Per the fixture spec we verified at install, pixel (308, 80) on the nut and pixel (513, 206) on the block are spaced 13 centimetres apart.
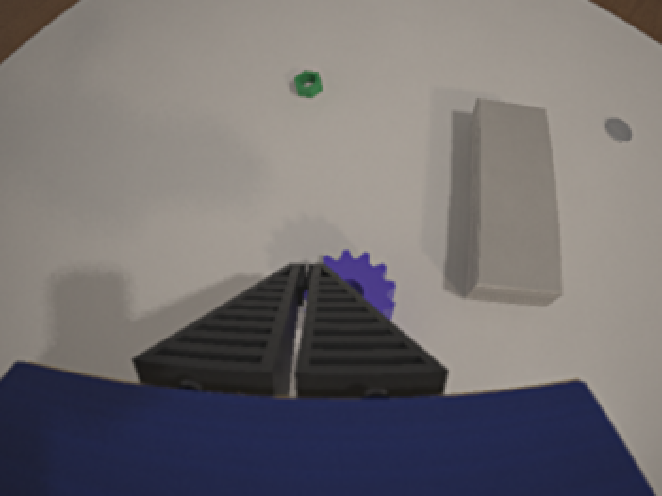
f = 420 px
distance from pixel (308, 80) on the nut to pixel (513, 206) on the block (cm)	13
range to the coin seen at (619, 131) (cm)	19
